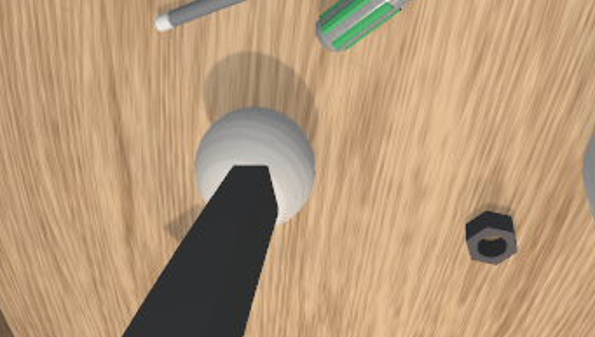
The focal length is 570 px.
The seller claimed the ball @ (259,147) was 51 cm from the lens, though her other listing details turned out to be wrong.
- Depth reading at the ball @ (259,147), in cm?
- About 24 centimeters.
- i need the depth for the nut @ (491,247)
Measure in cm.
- About 29.6 centimeters.
